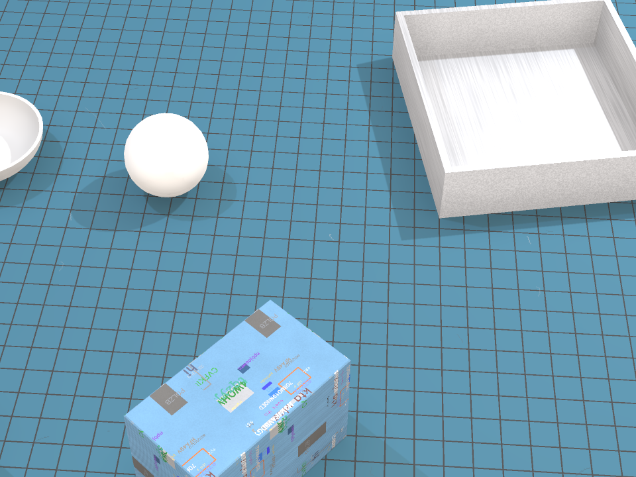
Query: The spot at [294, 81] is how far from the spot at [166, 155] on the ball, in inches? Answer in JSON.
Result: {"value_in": 7.6}
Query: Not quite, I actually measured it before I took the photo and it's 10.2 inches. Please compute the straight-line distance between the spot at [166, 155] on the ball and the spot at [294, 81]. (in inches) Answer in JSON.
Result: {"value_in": 10.2}
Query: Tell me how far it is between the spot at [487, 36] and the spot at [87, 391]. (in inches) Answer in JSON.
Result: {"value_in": 26.2}
